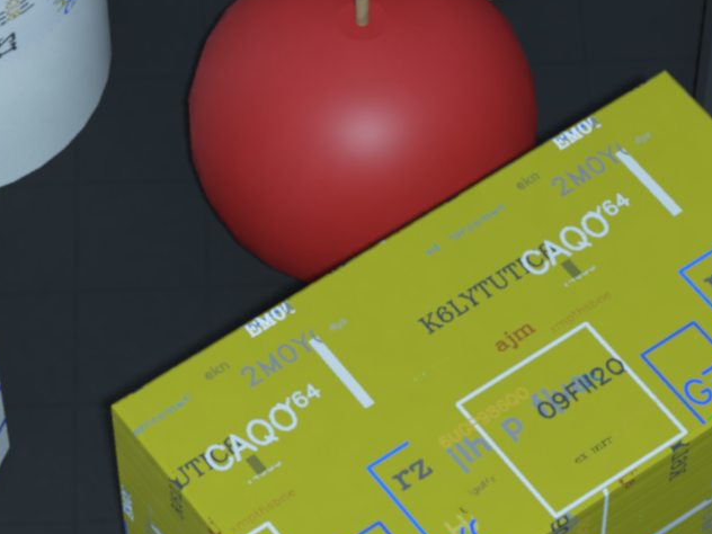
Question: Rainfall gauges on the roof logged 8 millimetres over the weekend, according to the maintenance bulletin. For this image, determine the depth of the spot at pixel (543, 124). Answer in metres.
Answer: 0.768

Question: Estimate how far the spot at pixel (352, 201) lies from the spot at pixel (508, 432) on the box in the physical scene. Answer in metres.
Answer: 0.076

